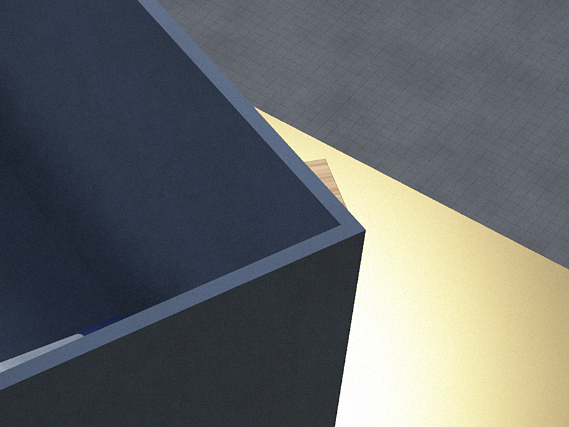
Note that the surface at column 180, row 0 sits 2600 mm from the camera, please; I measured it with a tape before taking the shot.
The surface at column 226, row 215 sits 868 mm from the camera.
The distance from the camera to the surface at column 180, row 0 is 2600 mm.
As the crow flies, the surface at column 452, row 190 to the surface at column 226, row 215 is 1555 mm.
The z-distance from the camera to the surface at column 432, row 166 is 2433 mm.
